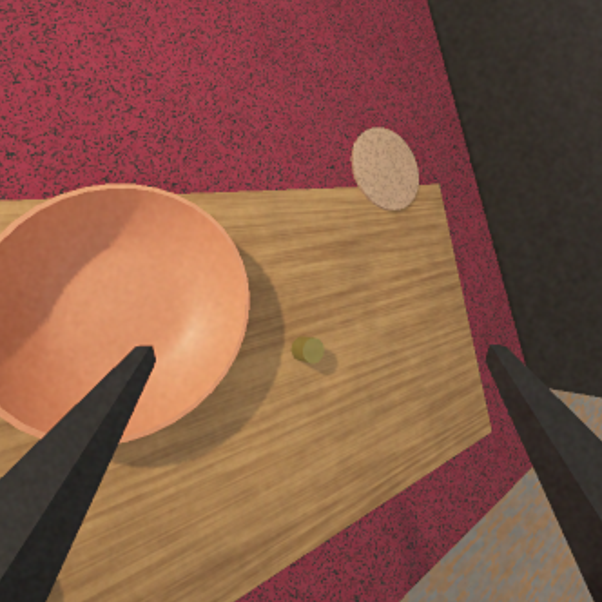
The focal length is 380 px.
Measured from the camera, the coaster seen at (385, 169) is 39.8 cm away.
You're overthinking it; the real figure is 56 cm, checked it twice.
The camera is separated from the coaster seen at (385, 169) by 56 cm.
